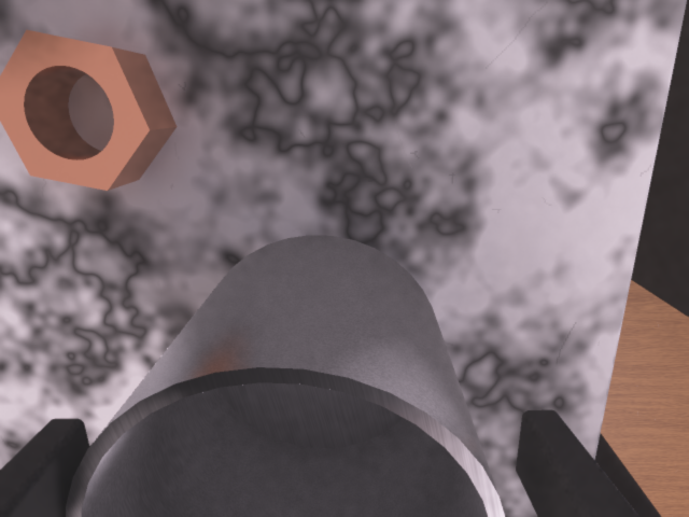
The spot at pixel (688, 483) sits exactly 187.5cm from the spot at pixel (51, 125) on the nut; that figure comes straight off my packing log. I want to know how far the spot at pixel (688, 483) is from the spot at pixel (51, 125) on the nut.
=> 187.5cm
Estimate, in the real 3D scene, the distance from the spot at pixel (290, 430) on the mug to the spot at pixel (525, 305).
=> 13.1cm
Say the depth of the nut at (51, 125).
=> 18.3cm
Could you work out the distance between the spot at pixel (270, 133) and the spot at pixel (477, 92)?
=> 8.6cm
